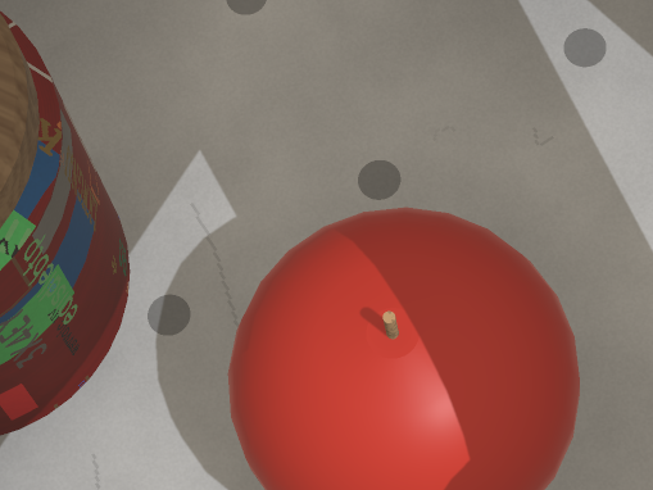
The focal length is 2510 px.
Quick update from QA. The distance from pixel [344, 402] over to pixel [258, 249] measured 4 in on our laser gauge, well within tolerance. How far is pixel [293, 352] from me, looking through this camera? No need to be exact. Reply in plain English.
22 in.
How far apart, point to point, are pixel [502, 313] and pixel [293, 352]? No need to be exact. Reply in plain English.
I get 2 in.
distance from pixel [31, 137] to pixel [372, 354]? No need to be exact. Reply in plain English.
4 in
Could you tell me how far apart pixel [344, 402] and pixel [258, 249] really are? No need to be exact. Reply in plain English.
4 in
